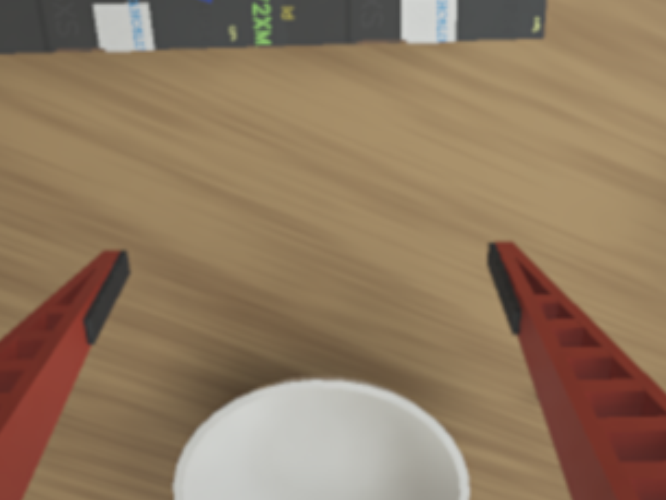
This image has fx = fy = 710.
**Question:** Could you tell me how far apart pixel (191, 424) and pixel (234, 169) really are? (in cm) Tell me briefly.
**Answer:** That's roughly 10.4 centimeters.

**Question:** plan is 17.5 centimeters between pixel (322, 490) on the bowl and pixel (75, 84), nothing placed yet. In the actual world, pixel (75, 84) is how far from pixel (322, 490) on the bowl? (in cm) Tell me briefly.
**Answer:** Just about 17.4 centimeters.

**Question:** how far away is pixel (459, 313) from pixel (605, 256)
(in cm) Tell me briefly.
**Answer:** Somewhere around 5.2 centimeters.

